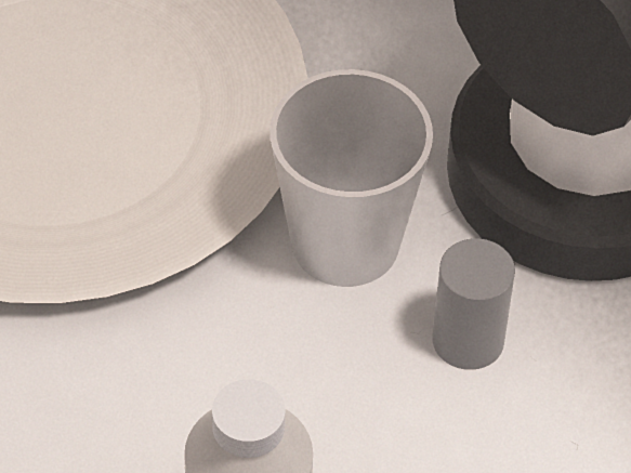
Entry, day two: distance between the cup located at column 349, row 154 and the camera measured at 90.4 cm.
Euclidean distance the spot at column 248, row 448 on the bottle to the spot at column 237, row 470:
1.1 cm
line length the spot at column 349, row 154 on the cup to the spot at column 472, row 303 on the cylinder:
8.9 cm
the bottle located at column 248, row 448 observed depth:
76.3 cm
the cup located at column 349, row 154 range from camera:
90.4 cm
